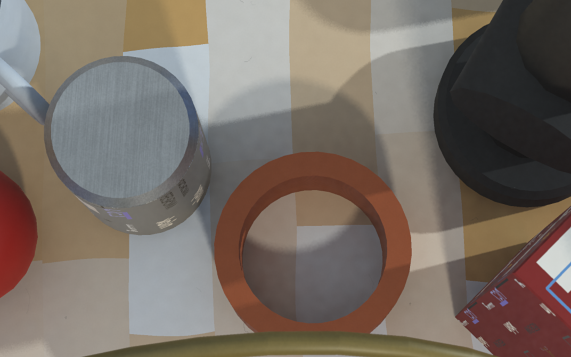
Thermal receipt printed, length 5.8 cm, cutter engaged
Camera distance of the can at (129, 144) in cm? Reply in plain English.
Along the camera's viewing axis, the can at (129, 144) is 72 cm out.
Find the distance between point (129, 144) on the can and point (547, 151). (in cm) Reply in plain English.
The segment joining point (129, 144) on the can and point (547, 151) has a length of 19.6 cm.
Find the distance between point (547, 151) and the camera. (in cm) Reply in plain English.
The camera is separated from point (547, 151) by 69.7 cm.
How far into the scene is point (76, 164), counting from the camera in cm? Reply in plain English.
The distance between the lens and point (76, 164) is 71.9 cm.
